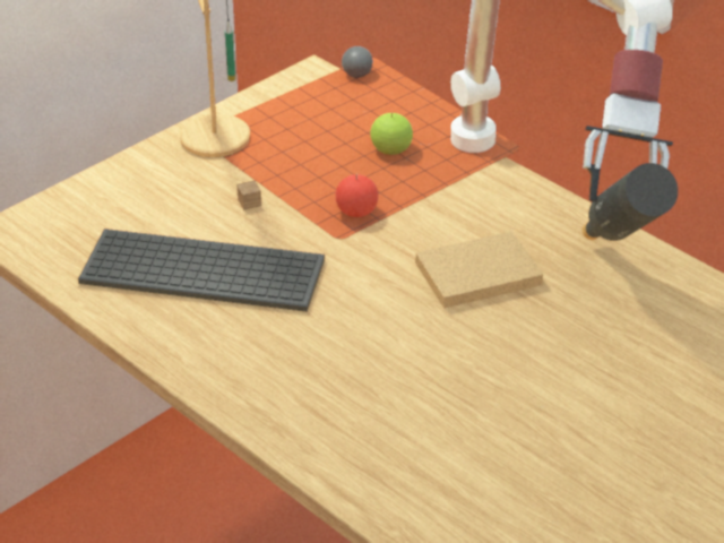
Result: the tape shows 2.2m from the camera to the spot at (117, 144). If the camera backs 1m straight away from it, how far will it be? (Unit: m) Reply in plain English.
That comes to 3.2m.
